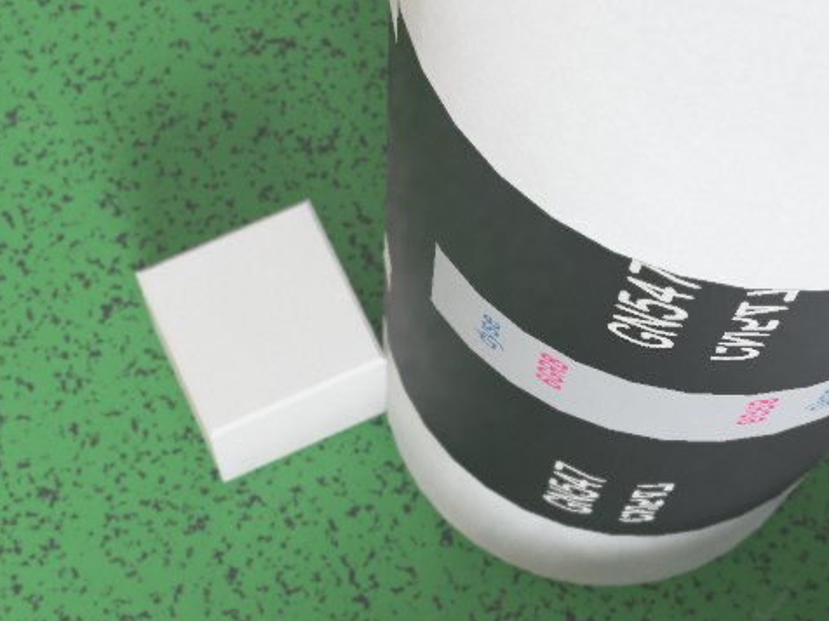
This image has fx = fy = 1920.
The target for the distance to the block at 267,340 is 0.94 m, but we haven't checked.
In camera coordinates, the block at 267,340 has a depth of 0.305 m.
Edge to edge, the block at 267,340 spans 0.031 m.
